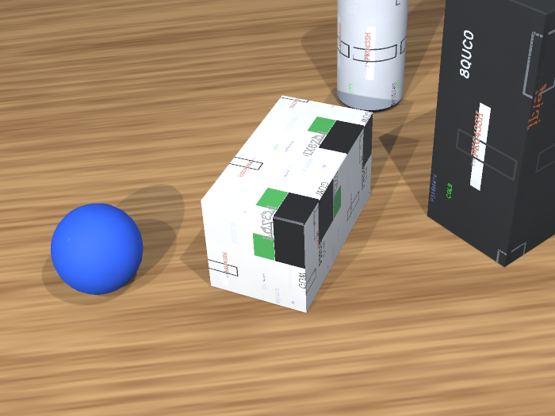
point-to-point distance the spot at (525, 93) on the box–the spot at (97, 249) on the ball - 25.7 cm.
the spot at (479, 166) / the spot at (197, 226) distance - 19.2 cm.
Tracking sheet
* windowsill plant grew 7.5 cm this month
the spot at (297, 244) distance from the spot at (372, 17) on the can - 22.3 cm.
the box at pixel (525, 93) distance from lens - 47.3 cm.
